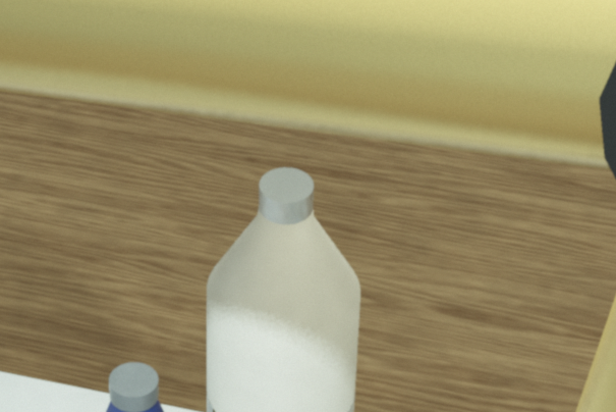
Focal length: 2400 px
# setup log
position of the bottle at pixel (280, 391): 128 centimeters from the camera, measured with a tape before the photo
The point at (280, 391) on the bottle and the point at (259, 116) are 41 centimeters apart.
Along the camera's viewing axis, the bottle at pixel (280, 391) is 128 centimeters out.
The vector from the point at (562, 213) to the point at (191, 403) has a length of 54 centimeters.
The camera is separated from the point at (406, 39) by 82 centimeters.
